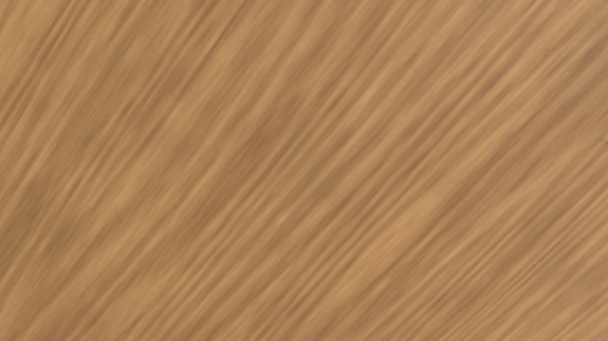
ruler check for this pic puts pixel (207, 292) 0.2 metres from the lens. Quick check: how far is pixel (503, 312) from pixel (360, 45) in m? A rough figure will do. 0.08
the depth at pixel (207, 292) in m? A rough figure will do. 0.2
